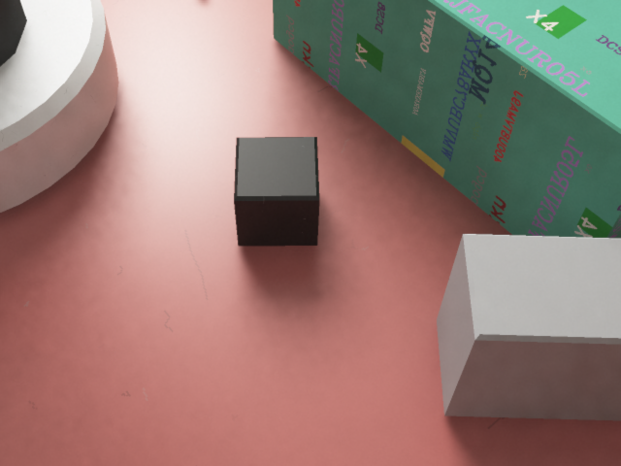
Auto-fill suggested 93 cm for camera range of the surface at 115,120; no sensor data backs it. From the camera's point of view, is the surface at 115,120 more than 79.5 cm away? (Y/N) N
